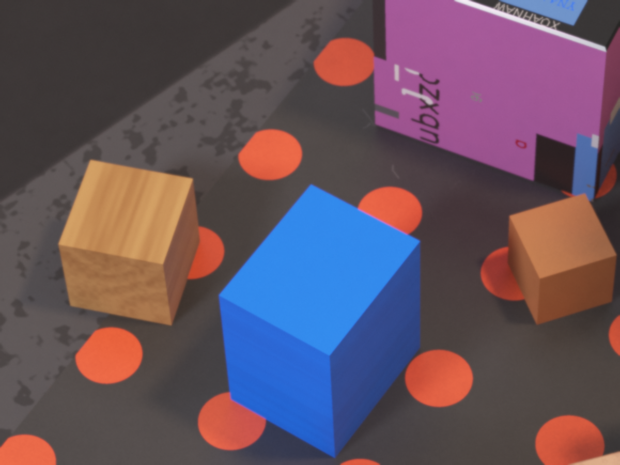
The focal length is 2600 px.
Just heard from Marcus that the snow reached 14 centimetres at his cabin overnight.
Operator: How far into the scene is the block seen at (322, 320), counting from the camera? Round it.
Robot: 69 centimetres.
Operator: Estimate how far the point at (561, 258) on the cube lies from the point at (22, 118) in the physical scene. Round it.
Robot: 116 centimetres.
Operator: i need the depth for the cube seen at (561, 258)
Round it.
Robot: 74 centimetres.
